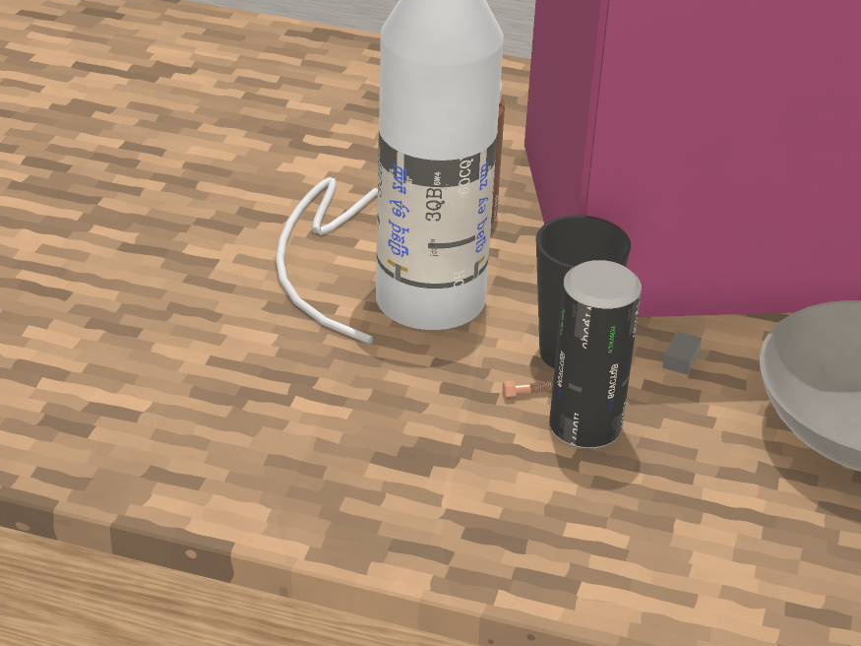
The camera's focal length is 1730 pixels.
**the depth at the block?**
1309 mm.

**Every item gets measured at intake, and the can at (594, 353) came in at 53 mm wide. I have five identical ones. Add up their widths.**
265 mm.

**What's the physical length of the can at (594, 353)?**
142 mm.

